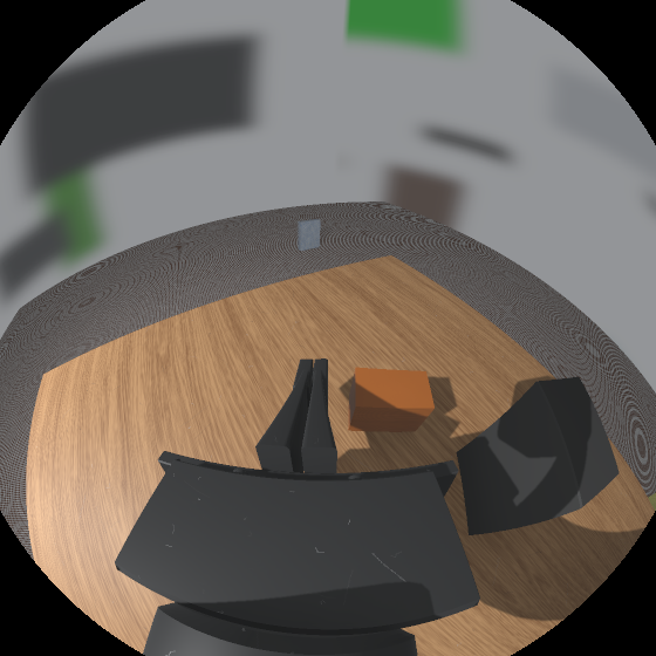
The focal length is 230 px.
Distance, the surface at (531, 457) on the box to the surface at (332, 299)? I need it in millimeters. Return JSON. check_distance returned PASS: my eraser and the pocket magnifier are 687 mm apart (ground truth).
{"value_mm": 232}
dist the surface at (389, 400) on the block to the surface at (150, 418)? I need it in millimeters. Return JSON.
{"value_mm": 176}
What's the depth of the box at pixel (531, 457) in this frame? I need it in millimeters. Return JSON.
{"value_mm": 66}
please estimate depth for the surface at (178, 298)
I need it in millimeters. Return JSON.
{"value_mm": 1784}
